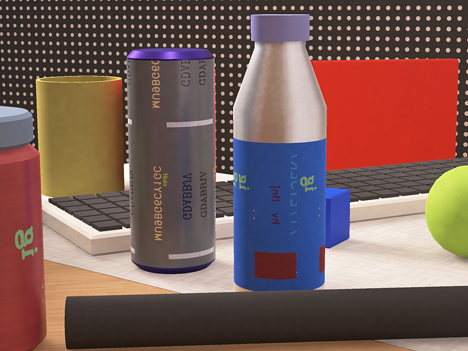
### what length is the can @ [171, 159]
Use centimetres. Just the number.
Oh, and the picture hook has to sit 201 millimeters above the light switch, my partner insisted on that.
13.5

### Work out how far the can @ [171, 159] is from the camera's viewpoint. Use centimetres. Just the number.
58.2

